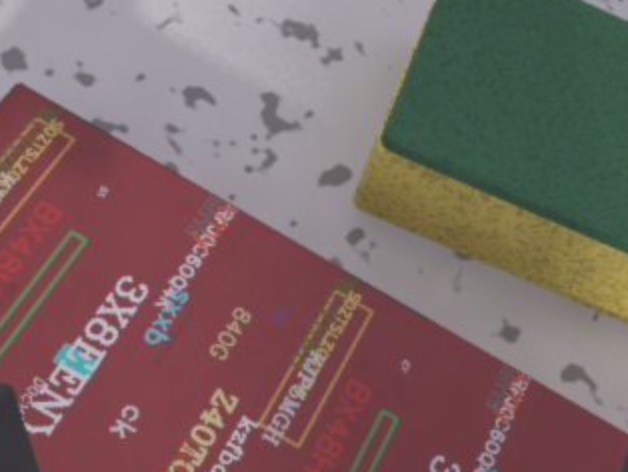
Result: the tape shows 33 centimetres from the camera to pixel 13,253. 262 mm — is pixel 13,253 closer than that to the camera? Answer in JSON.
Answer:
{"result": false}
